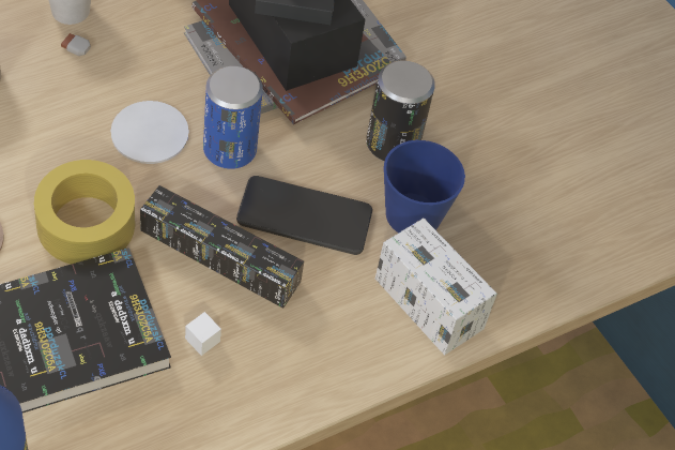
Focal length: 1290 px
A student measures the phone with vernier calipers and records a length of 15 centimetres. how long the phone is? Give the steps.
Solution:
Real size = 15.0 cm (as stated)
No estimate is needed, so the answer is 15.0 cm.
